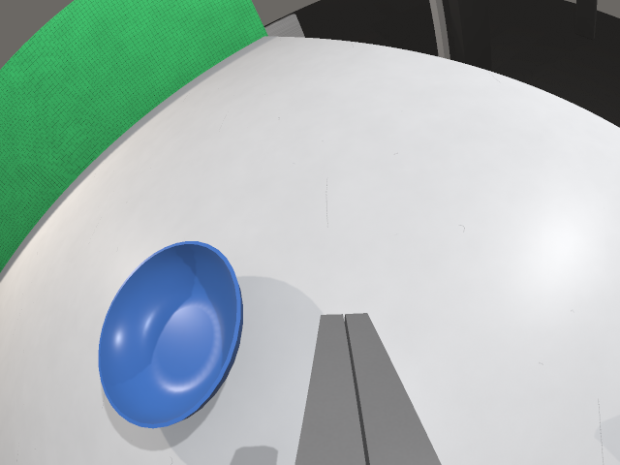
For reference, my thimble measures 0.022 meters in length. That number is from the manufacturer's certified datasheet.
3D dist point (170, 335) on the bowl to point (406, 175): 0.244 meters
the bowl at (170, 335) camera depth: 0.228 meters
